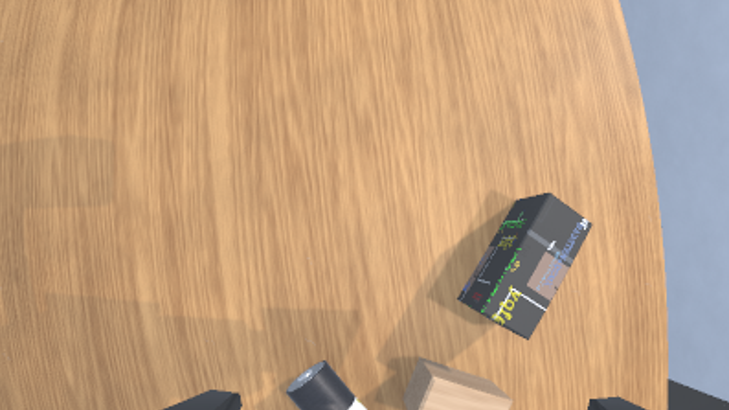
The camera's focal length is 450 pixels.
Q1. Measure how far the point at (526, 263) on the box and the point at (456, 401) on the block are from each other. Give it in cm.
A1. 7.1

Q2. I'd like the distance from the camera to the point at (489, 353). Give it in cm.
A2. 22.8

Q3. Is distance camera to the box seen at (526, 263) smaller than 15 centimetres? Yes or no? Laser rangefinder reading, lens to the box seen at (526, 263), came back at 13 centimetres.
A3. yes

